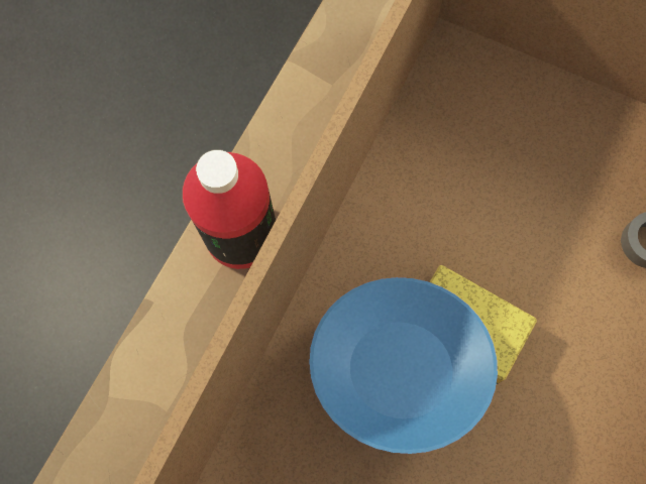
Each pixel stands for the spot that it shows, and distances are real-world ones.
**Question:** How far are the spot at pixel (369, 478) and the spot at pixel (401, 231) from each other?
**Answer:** 8.8 inches

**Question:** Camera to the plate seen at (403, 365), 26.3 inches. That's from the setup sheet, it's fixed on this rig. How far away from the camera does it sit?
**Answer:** 26.3 inches

